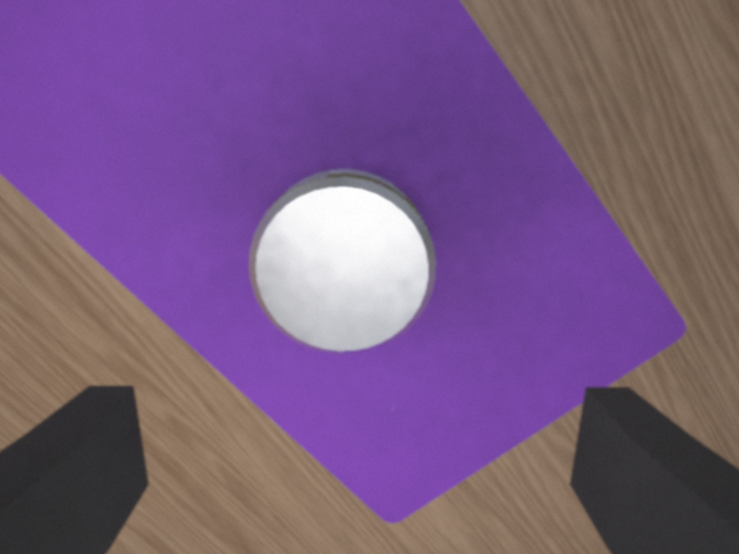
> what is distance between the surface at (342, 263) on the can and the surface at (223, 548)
about 22.9 cm
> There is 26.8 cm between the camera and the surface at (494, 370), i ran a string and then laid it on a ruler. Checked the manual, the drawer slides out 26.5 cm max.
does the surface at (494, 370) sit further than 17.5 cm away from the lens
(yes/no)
yes
